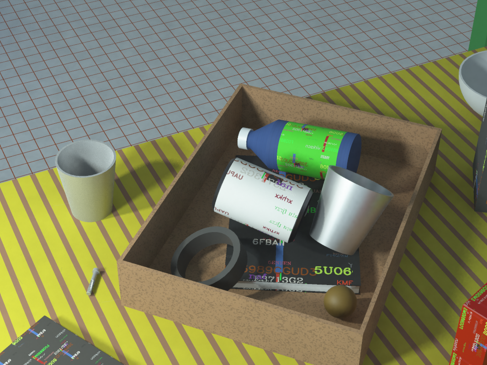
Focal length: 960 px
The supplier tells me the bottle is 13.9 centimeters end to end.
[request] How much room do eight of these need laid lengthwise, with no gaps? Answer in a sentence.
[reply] That would be 111.2 centimeters.
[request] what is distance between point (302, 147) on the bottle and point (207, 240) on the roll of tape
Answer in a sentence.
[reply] Point (302, 147) on the bottle and point (207, 240) on the roll of tape are 15.3 centimeters apart.
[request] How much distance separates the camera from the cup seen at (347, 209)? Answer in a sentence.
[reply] The cup seen at (347, 209) has a depth from the camera of 94.4 centimeters.
